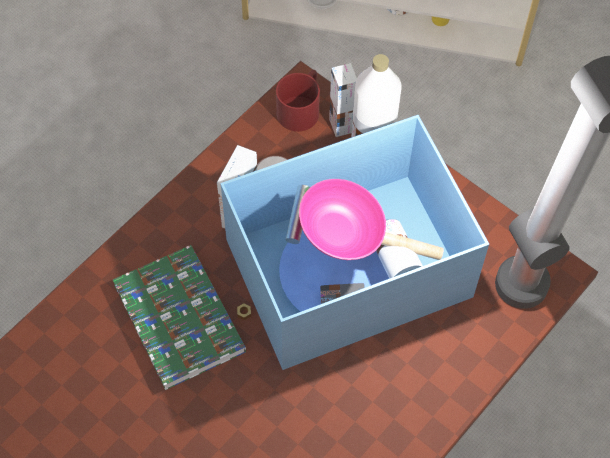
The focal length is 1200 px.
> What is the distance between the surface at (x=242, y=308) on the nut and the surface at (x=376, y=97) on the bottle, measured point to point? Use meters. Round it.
Approximately 0.5 meters.
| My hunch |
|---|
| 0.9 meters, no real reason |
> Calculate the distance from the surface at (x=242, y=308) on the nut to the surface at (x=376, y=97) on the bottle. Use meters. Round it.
Approximately 0.5 meters.
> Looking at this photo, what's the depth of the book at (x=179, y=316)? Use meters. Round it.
Approximately 2.3 meters.
